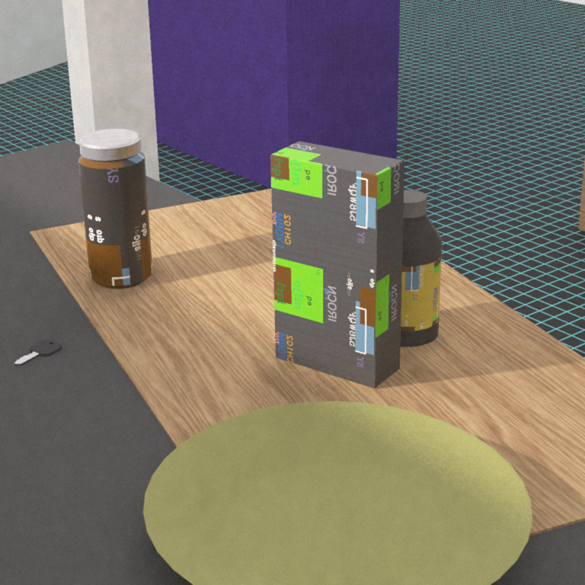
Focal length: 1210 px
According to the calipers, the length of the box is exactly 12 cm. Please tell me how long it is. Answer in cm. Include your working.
Real size = 12.0 cm (as stated)
No estimate is needed, so the answer is 12.0 cm.
